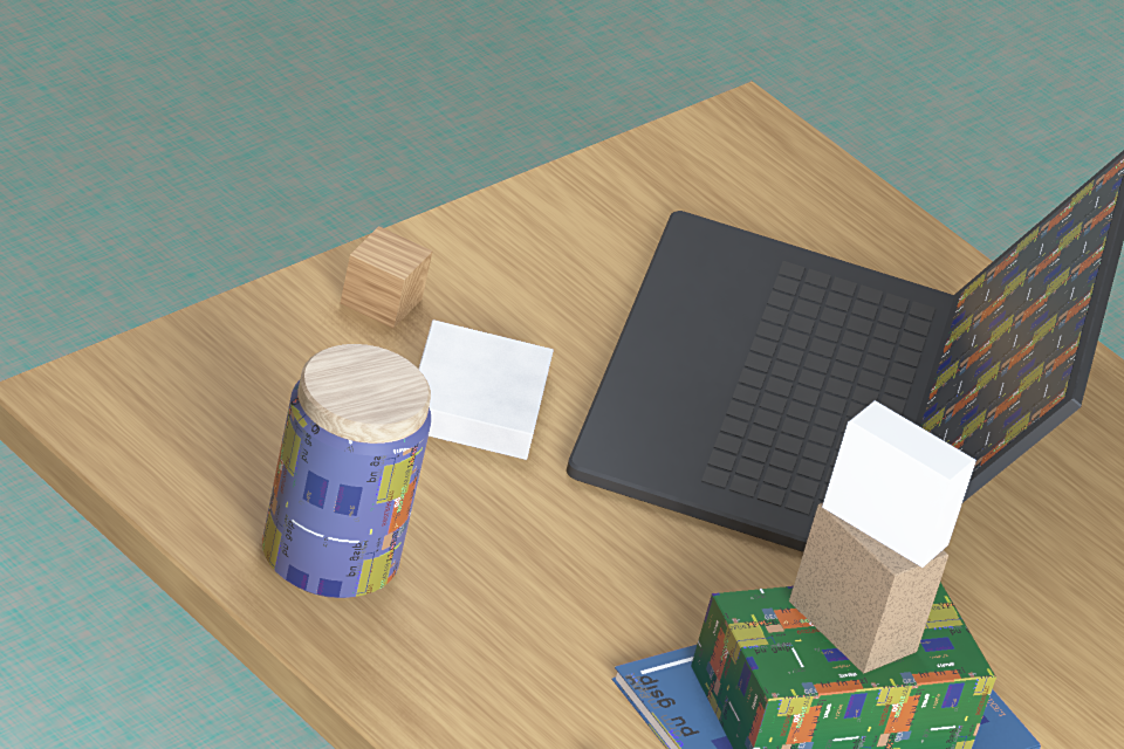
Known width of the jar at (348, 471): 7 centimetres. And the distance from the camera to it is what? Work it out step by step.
True size = 7.0 cm, as given
Endpoints: (278, 457), (416, 484)
Apparent size = √((416 − 278)² + (484 − 457)²) = 141 px
Focal length ≈ 4290 px
Depth = focal length × true size ÷ apparent size = 4290 × 7.0 ÷ 141 = 213.0 cm
